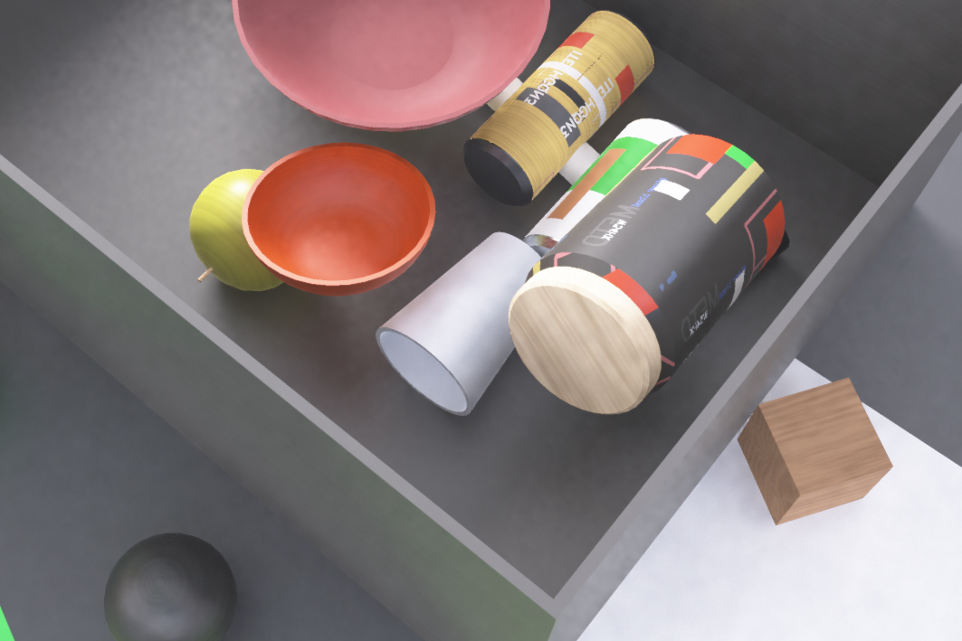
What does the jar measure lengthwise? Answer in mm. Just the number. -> 155
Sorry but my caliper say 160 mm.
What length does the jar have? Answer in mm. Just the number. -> 160
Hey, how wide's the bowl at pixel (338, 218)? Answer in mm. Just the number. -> 106
